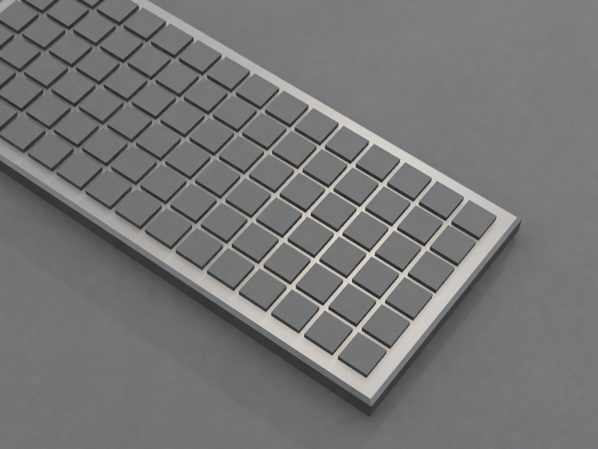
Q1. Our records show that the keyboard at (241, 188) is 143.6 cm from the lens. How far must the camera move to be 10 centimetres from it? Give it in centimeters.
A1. 133.6 centimetres.

